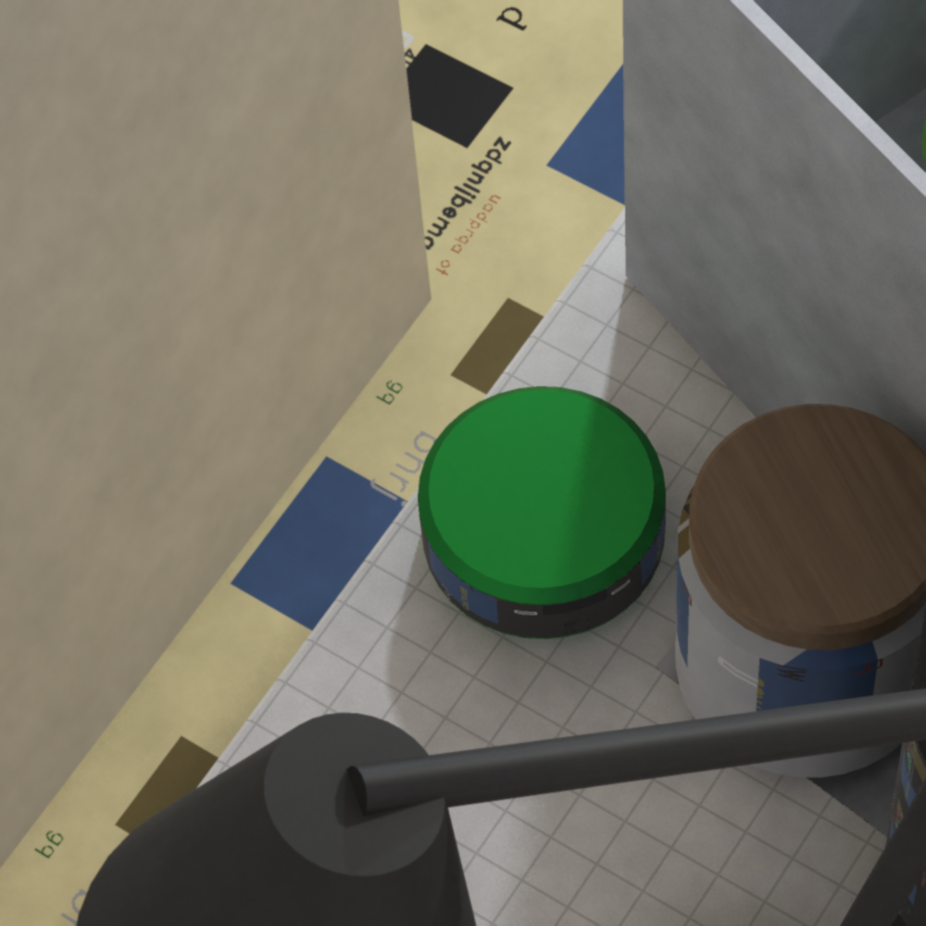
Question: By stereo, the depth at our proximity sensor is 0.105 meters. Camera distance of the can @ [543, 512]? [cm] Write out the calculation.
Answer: Real size: about 8.4 cm
Endpoints: (419, 512), (665, 512)
Size in pixels = 665 - 419 = 246 px
Focal length: about 3240 px
Depth = focal length * real size / size in pixels = 3240 * 8.4 / 246 = 110.6 cm
